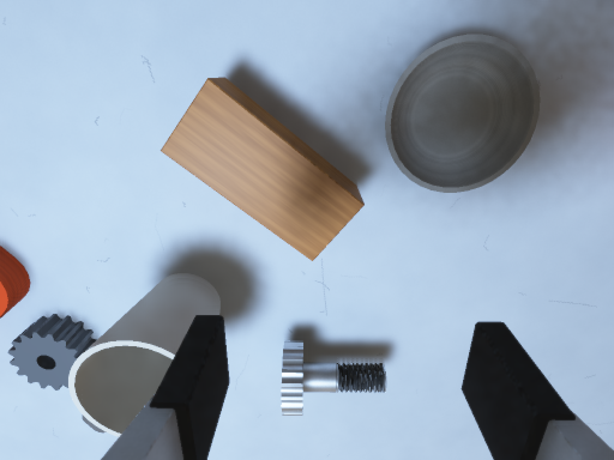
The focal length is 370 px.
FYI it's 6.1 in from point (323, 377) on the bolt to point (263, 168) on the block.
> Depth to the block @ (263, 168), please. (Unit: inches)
7.7 in
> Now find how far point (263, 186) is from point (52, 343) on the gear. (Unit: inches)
7.9 in
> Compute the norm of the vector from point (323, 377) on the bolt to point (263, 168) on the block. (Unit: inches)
6.1 in
